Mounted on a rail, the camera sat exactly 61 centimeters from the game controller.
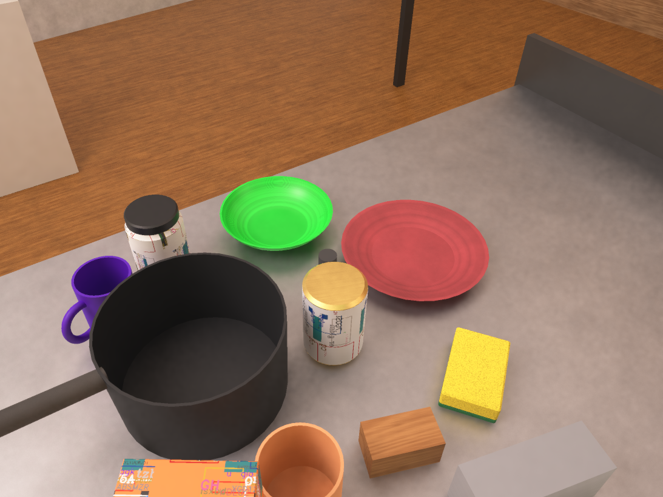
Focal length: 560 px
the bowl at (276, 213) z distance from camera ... 87.3 centimeters
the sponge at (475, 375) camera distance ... 63.7 centimeters
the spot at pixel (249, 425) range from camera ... 57.5 centimeters
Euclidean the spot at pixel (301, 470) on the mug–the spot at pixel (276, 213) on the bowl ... 41.4 centimeters
